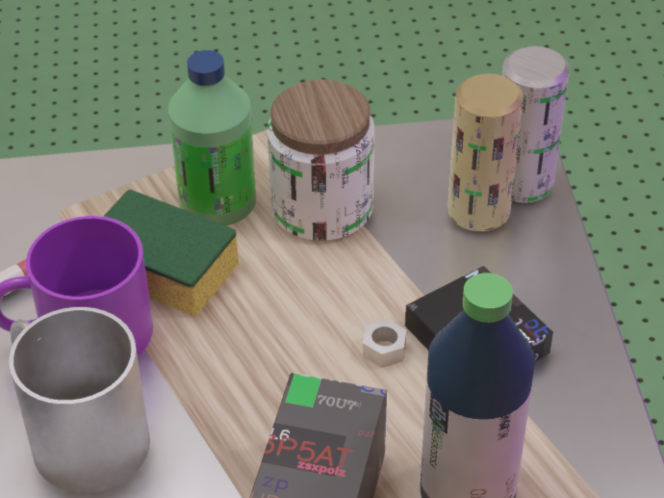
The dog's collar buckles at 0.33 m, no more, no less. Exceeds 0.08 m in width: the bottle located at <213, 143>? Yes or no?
No.
